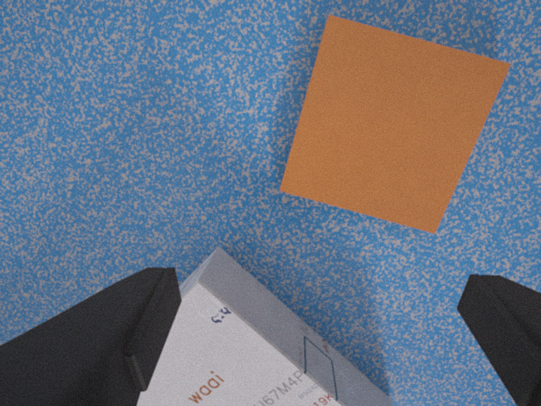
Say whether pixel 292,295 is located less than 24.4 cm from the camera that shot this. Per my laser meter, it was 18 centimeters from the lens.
yes
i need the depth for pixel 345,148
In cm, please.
approximately 14.6 cm
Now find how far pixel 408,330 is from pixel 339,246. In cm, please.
approximately 6.7 cm
